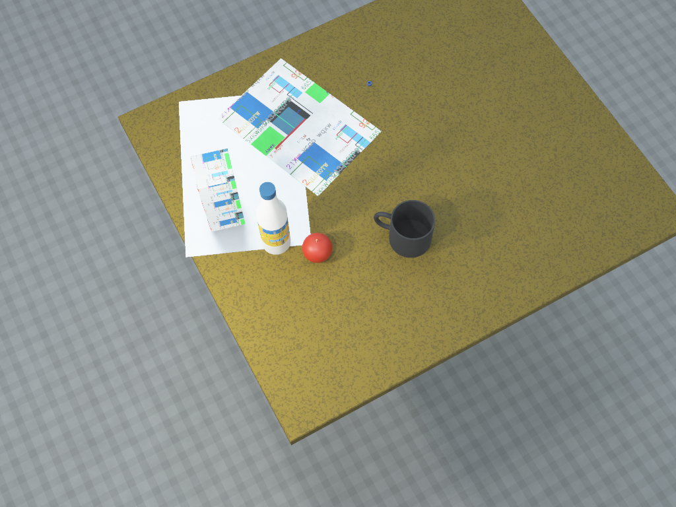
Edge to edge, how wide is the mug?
0.1m.

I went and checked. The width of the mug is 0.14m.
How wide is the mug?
0.14m.

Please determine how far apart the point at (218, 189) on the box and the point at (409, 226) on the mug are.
0.57m.

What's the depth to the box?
2.45m.

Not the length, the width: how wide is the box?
0.1m.

